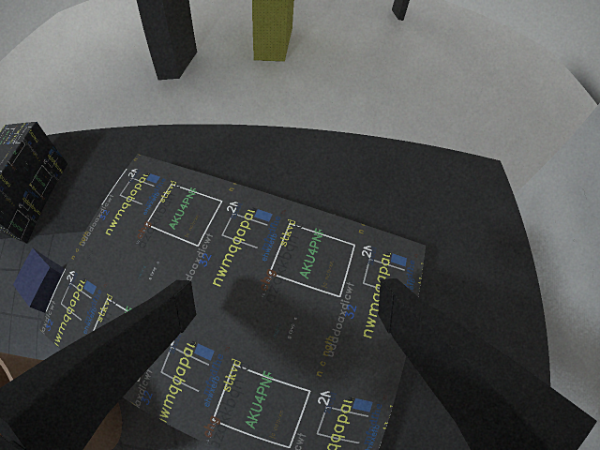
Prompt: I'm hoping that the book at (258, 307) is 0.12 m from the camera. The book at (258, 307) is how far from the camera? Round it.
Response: Around 0.16 m.

